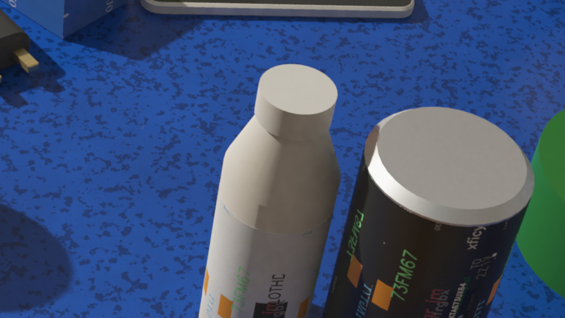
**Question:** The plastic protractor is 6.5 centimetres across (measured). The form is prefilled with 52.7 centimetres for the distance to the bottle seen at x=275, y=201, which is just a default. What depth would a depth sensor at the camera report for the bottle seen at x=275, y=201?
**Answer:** 51.9 centimetres, roughly.

